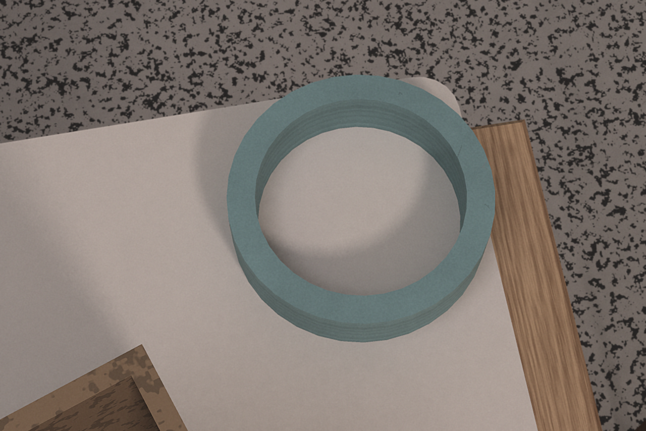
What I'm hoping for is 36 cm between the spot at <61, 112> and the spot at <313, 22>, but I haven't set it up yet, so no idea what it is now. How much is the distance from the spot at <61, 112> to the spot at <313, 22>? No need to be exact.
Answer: Somewhere around 32 cm.
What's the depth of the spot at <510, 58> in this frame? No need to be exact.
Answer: Around 153 cm.
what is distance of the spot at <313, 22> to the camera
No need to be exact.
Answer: Approximately 155 cm.
